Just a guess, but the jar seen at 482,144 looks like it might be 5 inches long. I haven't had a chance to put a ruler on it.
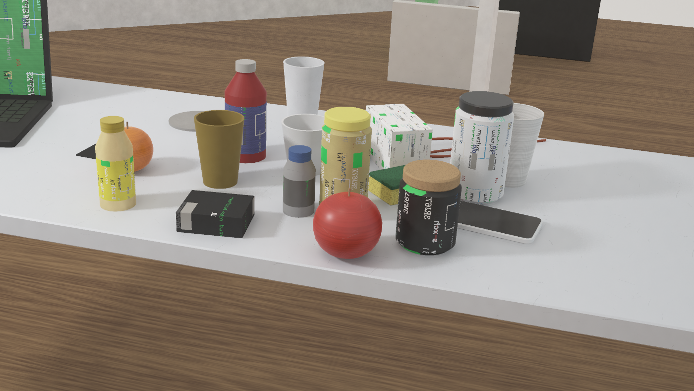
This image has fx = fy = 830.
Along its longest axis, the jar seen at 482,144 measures 6 inches.
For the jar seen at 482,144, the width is 3 inches.
